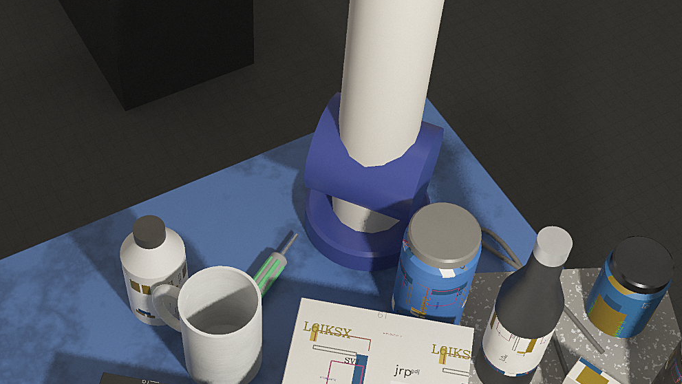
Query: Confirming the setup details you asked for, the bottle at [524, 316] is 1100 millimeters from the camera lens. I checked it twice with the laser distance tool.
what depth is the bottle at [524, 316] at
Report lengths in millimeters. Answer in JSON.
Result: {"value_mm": 1100}
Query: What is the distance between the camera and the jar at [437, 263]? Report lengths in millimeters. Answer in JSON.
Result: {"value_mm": 1133}
